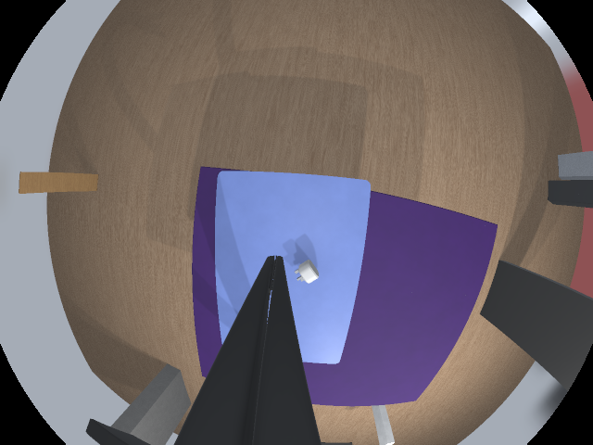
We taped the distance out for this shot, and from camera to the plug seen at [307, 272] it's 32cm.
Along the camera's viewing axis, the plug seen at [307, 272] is 32cm out.
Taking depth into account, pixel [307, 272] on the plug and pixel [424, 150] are 85cm apart.
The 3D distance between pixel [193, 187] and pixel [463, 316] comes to 116cm.
